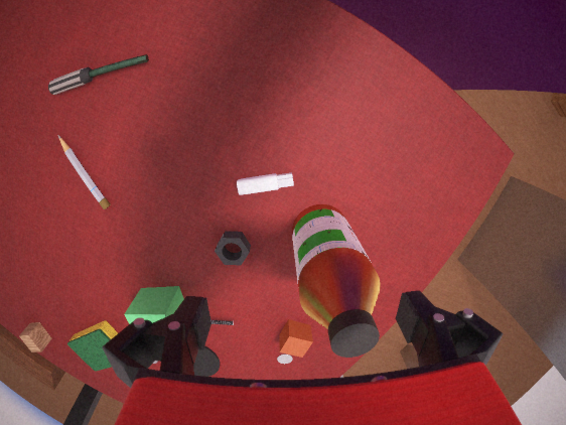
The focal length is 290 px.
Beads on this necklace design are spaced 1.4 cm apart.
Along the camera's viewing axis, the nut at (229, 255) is 30.3 cm out.
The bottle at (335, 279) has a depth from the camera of 18 cm.
